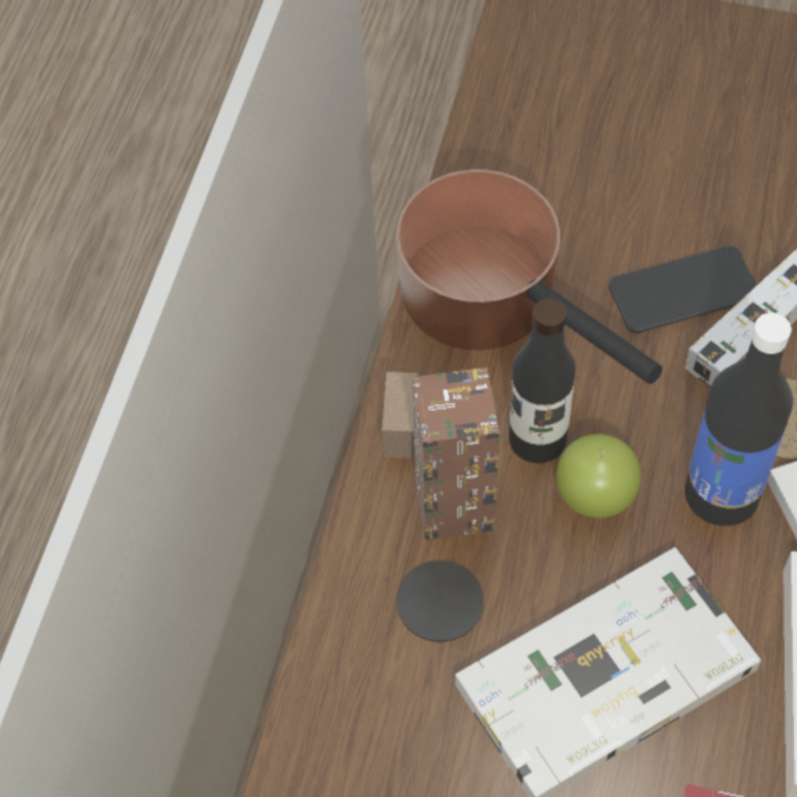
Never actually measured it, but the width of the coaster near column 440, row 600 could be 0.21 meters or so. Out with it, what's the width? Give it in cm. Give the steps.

Depth ≈ 161.4 cm
Edges: (397, 600), (483, 600)
Size in the image = 483 − 397 = 86 px
Focal length ≈ 1660 px
Physical size = depth × size in the image ÷ focal length = 161.4 × 86 ÷ 1660 = 8.4 cm
